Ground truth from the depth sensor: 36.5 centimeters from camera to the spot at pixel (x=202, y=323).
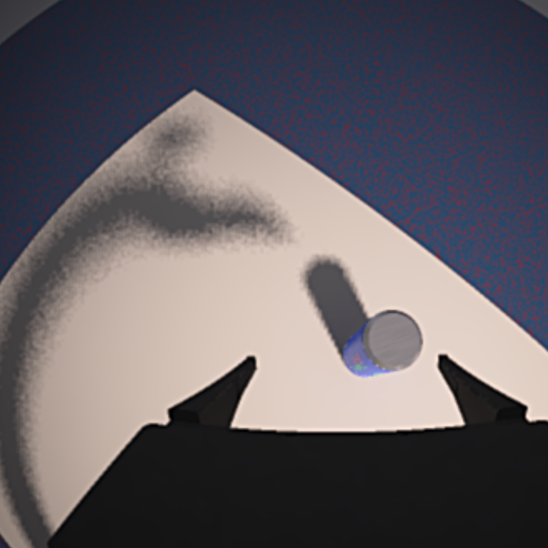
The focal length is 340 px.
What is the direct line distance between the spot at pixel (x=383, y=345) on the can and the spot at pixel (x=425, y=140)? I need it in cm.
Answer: 138.3 centimeters
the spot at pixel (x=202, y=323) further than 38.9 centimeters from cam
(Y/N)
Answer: N
